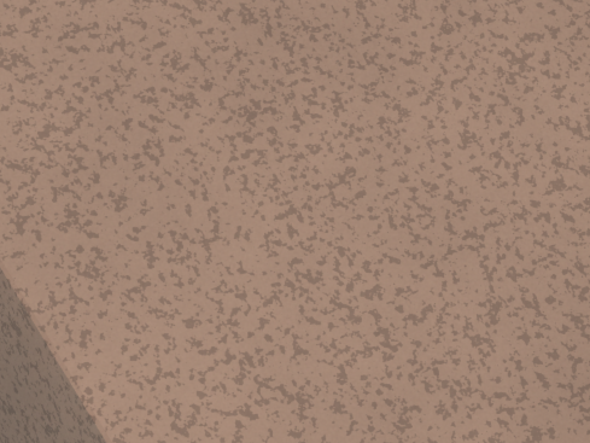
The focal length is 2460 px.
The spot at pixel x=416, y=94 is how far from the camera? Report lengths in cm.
57.2 centimetres.
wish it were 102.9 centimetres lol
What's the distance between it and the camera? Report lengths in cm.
57.2 centimetres.
